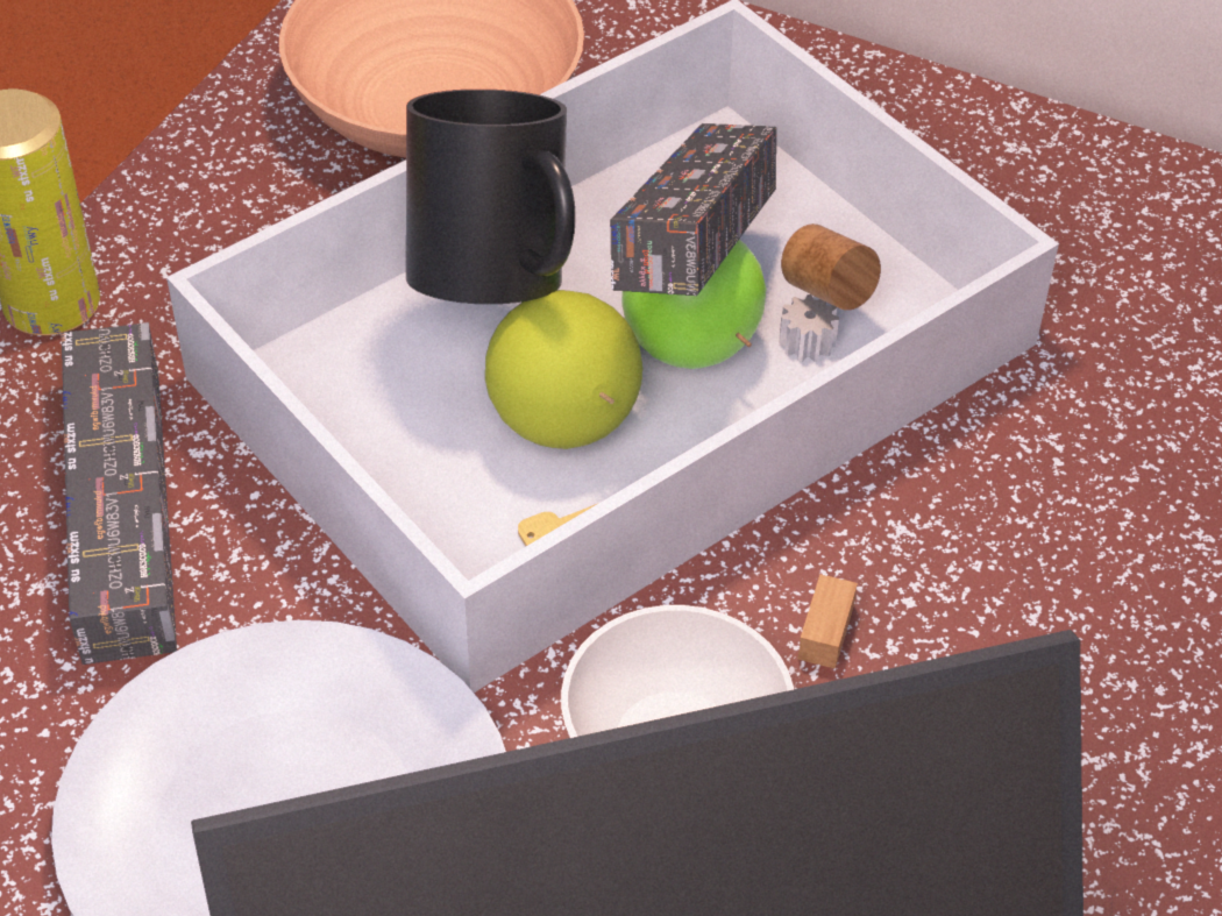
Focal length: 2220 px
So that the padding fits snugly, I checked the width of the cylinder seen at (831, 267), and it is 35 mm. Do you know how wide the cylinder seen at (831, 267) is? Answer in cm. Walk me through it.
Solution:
Actual size = 3.5 cm (your figure)
Answer: 3.5 cm
